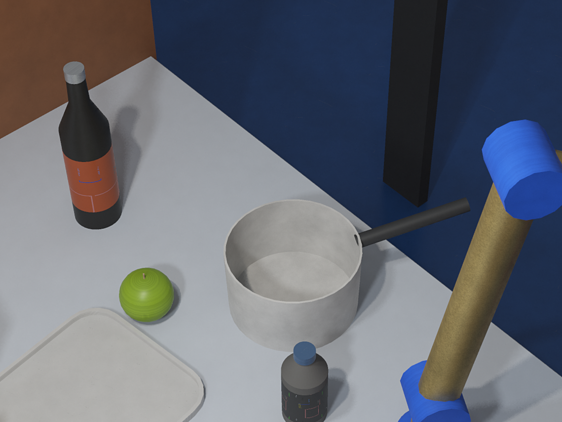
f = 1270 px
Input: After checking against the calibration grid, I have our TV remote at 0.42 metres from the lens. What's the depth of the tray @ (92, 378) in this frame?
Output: Its depth is about 1.82 metres.
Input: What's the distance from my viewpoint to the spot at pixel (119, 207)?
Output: Close to 2.03 metres.
